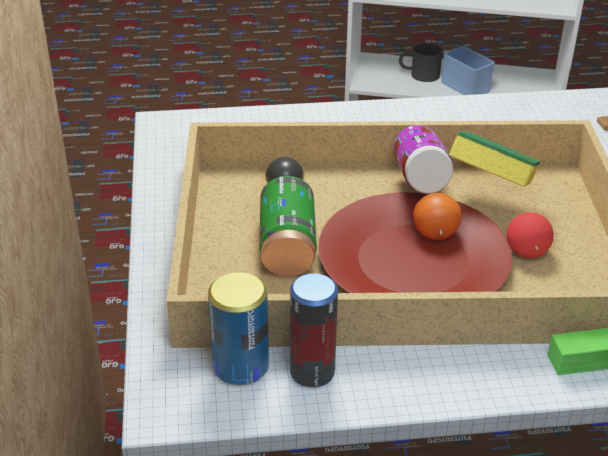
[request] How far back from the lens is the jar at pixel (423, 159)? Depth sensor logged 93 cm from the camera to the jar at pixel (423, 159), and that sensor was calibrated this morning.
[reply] 93 cm
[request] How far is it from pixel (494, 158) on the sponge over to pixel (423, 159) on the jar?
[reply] 7.1 cm
